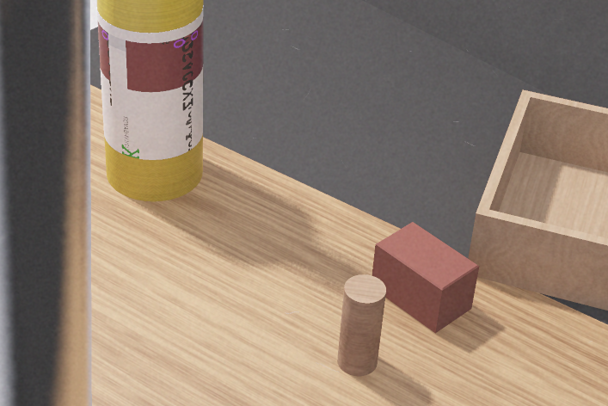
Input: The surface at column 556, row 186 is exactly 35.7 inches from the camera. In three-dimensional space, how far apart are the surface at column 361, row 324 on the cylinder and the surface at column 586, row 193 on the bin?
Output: 9.8 inches
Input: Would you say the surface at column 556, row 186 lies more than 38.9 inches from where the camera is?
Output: no
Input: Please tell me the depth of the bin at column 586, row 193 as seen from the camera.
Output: 35.5 inches
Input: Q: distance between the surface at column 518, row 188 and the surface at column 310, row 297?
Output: 7.3 inches
